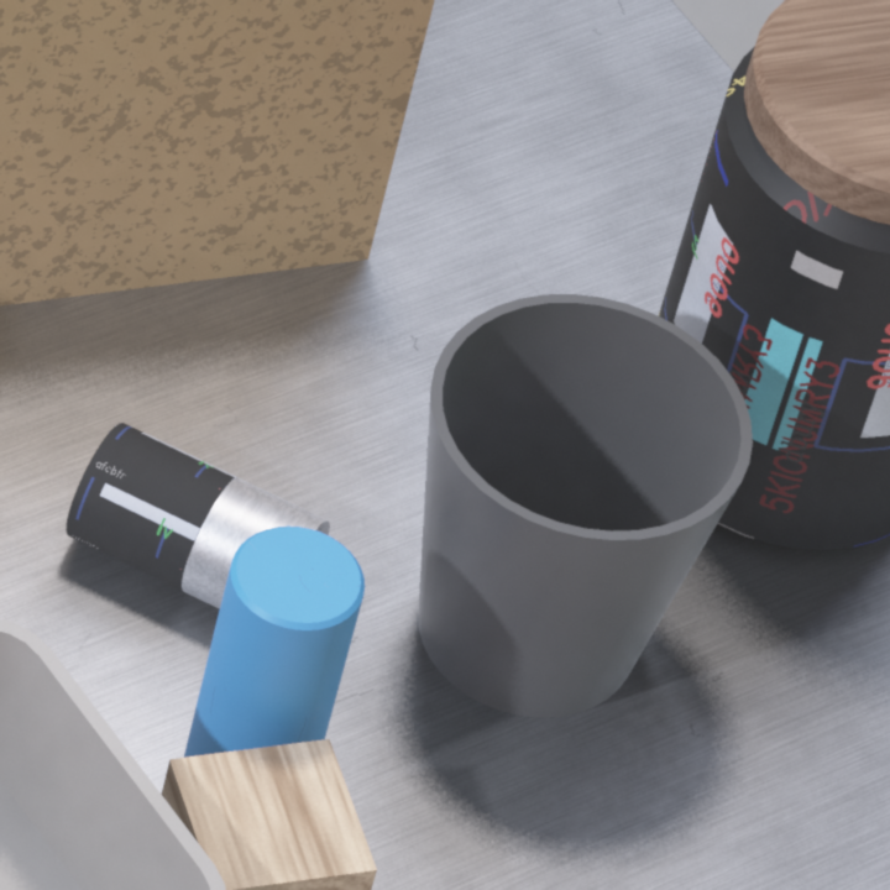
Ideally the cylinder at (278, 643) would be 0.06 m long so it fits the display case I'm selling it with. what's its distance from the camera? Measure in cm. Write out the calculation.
Physical size ≈ 5.8 cm
Opposite edges: (255, 748), (309, 529)
Size in pixels = √((309 − 255)² + (748 − 529)²) = 226 px
Focal length ≈ 6460 px
Depth = focal length × physical size / size in pixels = 6460 × 5.8 / 226 = 165.8 cm
